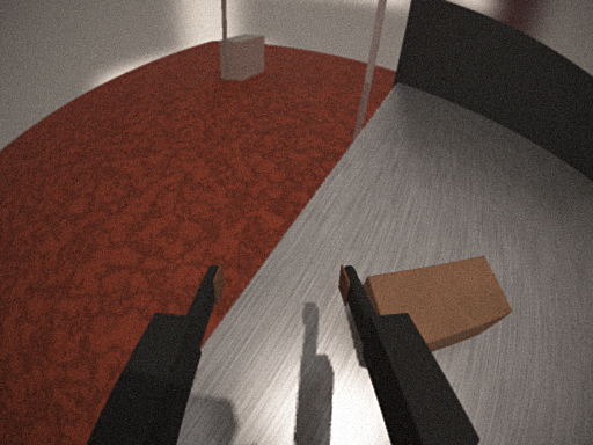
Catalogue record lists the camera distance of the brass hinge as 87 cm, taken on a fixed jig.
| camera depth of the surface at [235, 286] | 118.9 cm. |
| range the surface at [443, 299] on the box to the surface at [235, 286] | 111.2 cm. |
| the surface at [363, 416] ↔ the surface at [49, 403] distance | 142.5 cm. |
